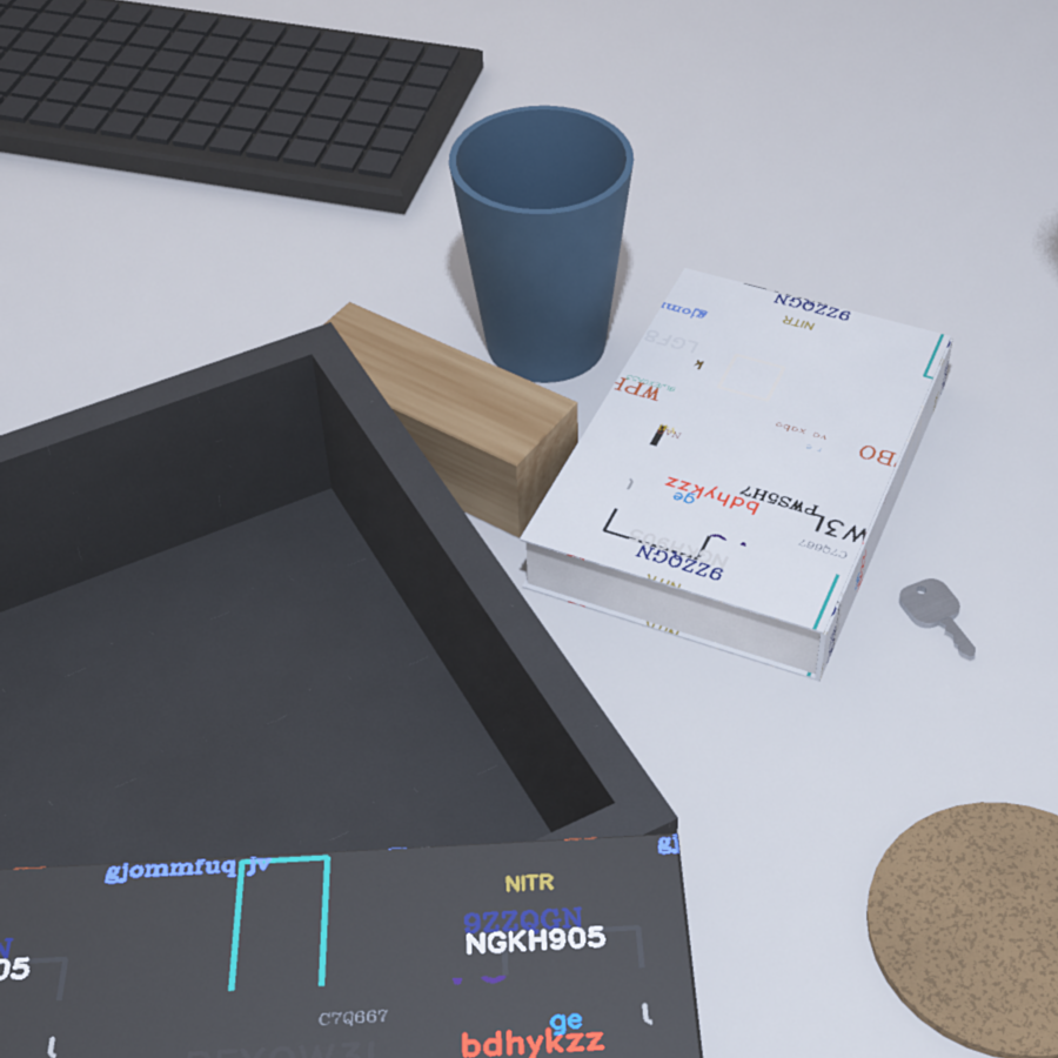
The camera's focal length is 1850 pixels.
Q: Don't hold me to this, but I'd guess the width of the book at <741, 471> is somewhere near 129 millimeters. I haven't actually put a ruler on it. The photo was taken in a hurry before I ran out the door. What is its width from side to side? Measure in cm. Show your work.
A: Distance from the camera ~ 72.8 cm
Endpoints: (602, 405), (885, 524)
Span in the image = sqrt((885 - 602)**2 + (524 - 405)**2) = 307 px
Physical span = distance from the camera * span in the image / focal length = 72.8 * 307 / 1850 = 12.1 cm
